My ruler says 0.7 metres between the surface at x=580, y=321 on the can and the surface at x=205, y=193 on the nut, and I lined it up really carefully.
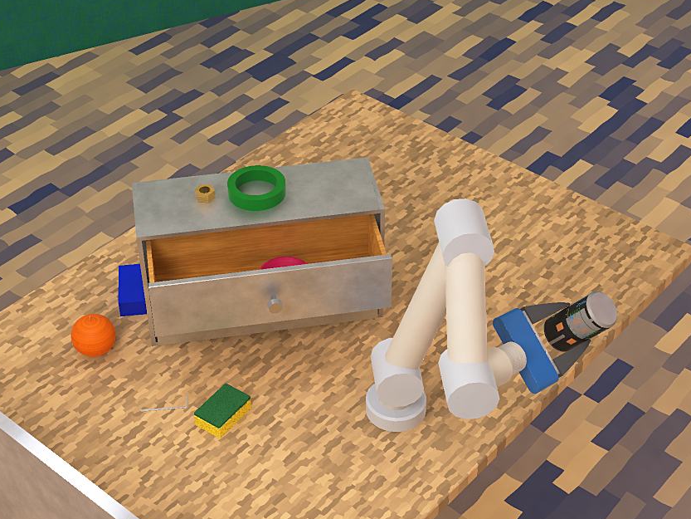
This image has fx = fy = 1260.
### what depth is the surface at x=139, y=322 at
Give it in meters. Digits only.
2.42

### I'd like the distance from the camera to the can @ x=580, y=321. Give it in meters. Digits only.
2.1

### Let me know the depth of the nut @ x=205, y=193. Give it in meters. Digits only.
2.27

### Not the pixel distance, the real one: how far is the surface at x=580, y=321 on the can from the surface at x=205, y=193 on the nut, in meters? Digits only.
0.7

